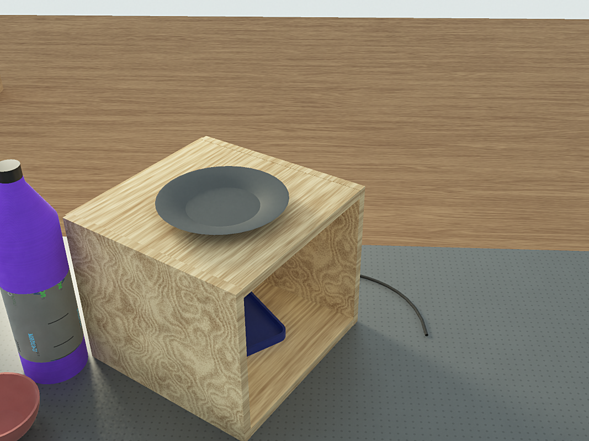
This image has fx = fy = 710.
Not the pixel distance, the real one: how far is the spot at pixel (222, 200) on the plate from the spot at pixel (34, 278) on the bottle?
9.8in
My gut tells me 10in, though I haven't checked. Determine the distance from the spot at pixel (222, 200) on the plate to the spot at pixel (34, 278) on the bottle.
9.8in
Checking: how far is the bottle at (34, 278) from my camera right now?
34in
